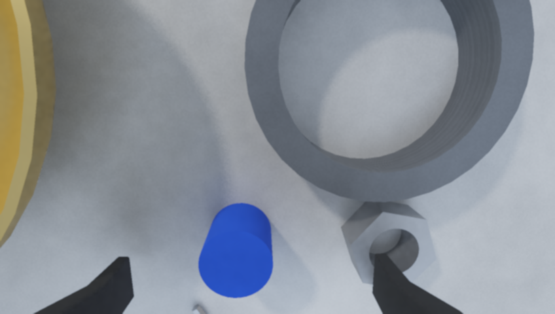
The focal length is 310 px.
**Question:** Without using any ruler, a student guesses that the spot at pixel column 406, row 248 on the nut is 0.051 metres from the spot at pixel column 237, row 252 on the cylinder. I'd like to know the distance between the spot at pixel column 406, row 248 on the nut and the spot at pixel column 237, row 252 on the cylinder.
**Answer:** 0.076 metres

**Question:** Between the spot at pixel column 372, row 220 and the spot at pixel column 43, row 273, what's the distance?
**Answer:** 0.147 metres

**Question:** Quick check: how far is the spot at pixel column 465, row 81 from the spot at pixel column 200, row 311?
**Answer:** 0.152 metres

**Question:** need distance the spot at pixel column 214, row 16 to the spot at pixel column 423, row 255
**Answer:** 0.127 metres

